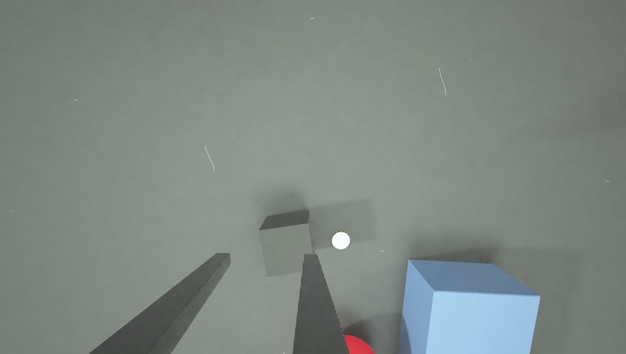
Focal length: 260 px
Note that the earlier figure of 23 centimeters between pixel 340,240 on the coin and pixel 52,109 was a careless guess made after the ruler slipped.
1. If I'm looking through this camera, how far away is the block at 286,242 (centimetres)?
23
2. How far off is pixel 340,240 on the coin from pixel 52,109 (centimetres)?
31.7
